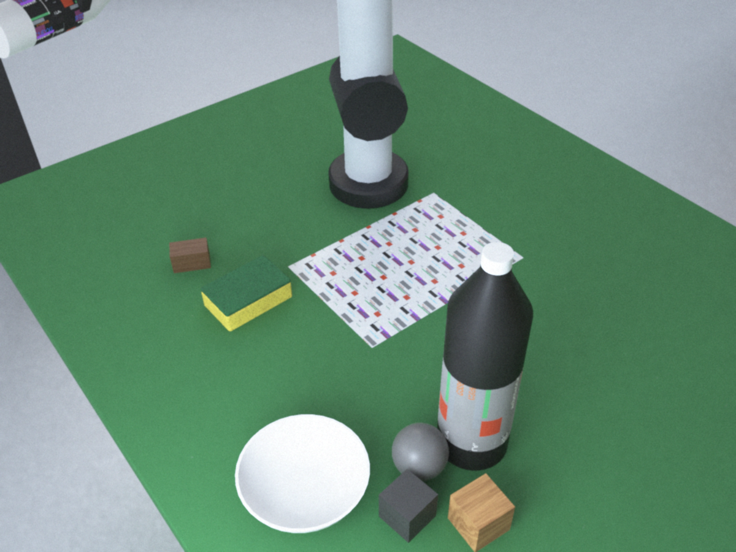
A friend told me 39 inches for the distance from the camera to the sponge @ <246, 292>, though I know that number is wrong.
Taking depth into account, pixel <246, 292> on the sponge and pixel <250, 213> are 8.9 inches apart.
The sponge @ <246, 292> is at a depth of 43.3 inches.
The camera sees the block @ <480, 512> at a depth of 32.9 inches.
